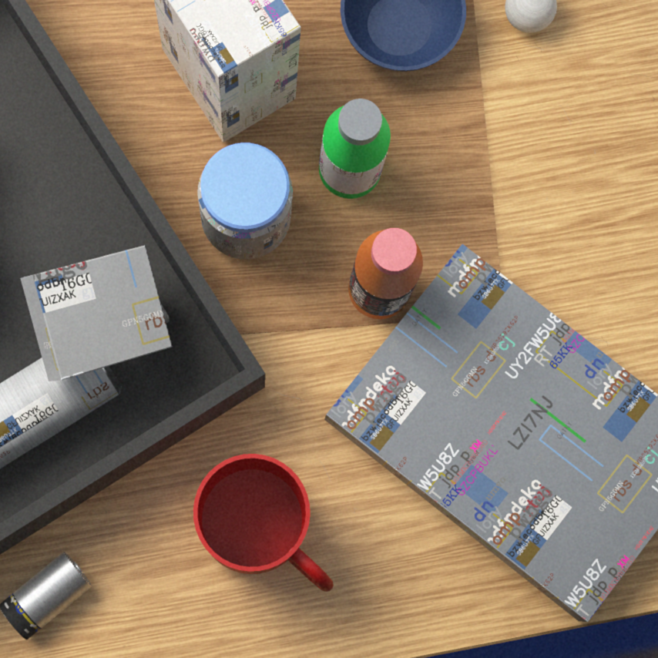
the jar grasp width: 6.6 cm
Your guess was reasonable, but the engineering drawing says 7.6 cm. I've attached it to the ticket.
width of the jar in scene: 7.6 cm
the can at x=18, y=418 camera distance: 136.8 cm
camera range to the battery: 137.2 cm
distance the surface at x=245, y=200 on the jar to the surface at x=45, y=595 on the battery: 36.9 cm
